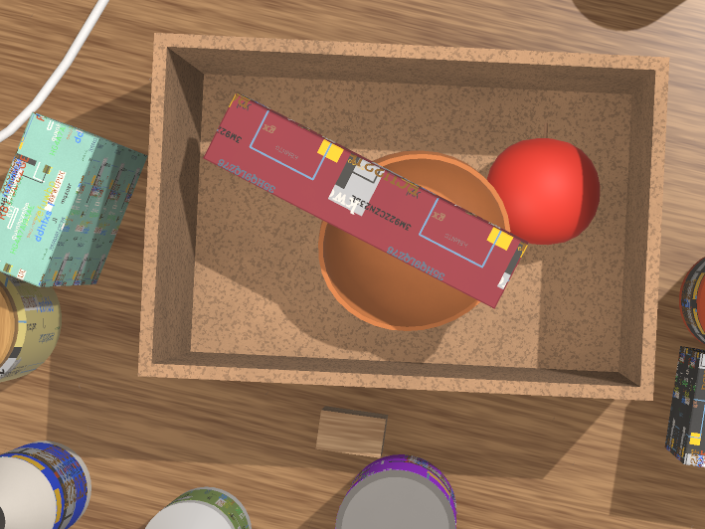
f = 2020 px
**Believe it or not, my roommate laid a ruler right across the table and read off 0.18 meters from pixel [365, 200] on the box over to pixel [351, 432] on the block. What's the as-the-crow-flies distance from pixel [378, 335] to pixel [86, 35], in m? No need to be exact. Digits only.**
0.28

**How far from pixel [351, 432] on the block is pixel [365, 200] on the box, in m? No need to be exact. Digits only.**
0.18

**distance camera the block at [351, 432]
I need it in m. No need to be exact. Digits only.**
1.31

